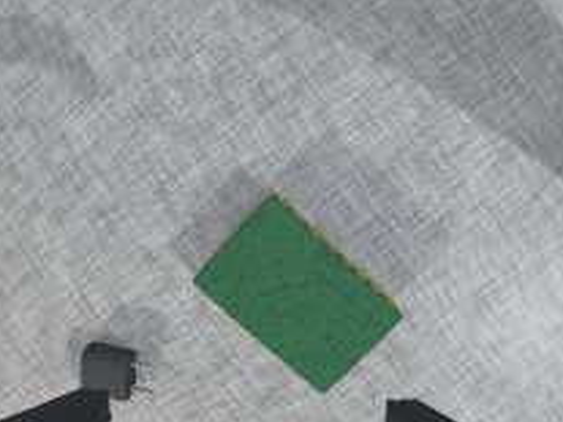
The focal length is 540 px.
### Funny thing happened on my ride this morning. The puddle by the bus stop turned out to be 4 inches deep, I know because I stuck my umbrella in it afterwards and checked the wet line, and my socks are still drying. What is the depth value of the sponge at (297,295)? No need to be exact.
Along the camera's viewing axis, the sponge at (297,295) is 12 inches out.

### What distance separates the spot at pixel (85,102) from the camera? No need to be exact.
The distance from the camera to the spot at pixel (85,102) is 13 inches.

